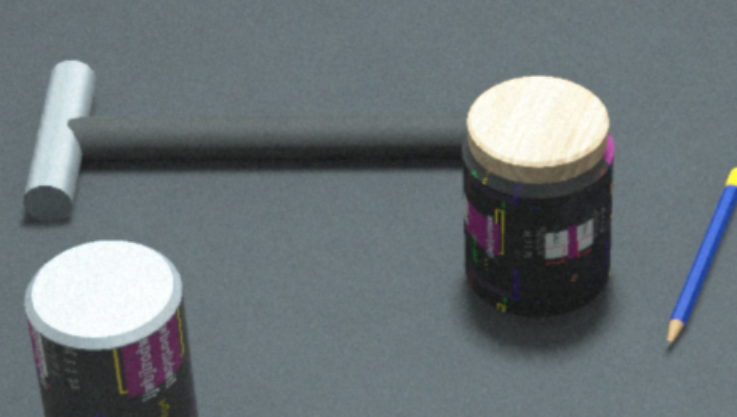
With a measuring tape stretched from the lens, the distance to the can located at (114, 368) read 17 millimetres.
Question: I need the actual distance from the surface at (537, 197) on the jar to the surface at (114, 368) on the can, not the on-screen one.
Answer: Just about 233 millimetres.

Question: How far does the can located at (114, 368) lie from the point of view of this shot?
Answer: 17 millimetres can't be right. It looks like about 1179 millimetres.

